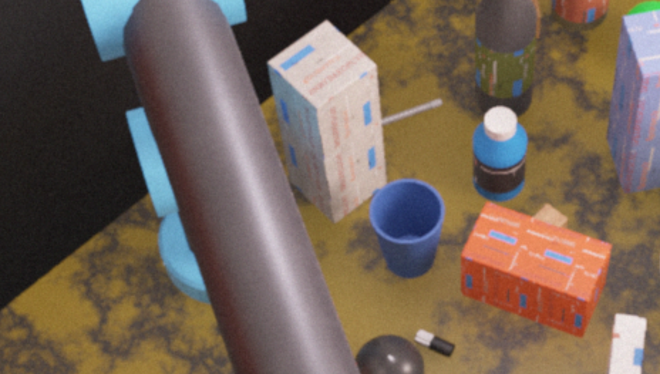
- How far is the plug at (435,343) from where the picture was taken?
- about 143 cm
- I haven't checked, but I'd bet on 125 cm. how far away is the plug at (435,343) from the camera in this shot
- about 143 cm
